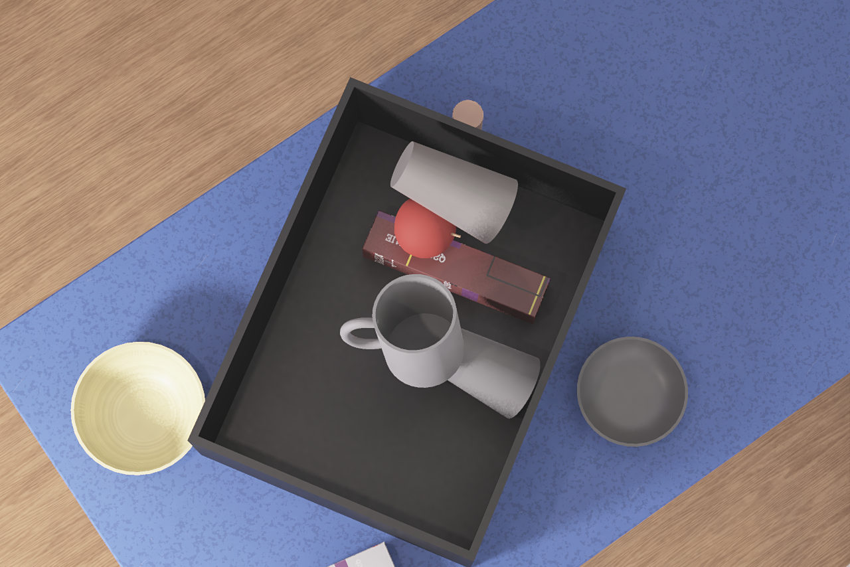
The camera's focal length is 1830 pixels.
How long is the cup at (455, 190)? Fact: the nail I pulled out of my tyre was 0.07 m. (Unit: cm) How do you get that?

Distance ≈ 179.9 cm
Endpoints: (396, 165), (508, 214)
Apparent size = √((508 − 396)² + (214 − 165)²) = 122 px
Physical size = distance × apparent size / focal length = 179.9 × 122 / 1830 = 12.0 cm
